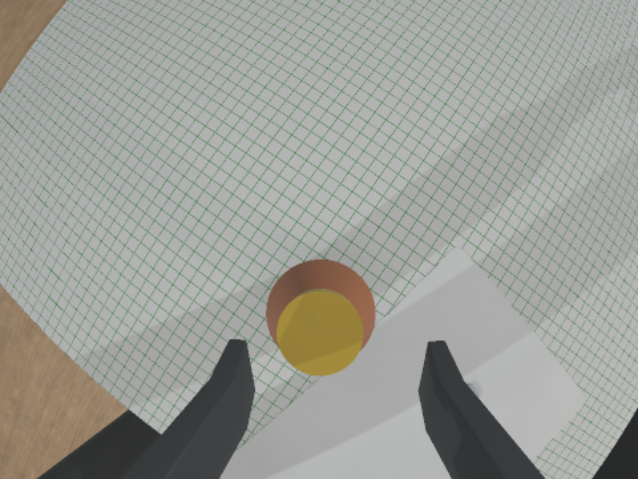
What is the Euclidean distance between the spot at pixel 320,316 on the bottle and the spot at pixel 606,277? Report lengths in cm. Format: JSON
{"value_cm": 31.1}
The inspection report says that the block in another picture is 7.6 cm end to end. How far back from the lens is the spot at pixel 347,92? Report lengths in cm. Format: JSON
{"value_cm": 30.9}
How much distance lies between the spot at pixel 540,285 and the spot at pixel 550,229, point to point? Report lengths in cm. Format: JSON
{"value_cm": 4.9}
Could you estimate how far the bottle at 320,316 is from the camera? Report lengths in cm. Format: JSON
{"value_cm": 13.4}
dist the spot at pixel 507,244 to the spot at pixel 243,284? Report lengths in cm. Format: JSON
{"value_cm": 21.4}
